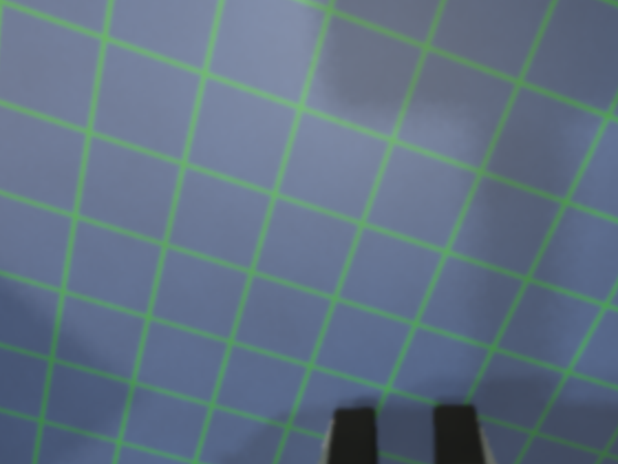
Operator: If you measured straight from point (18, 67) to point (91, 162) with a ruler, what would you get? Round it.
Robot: 0.02 m
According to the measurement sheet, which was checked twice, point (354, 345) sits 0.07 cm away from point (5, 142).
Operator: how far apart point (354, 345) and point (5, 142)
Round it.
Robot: About 0.07 m, going by the photo. Is 0.07 cm a typo?
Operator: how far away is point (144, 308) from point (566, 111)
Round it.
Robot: 0.09 m
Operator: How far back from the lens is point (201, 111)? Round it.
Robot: 0.11 m
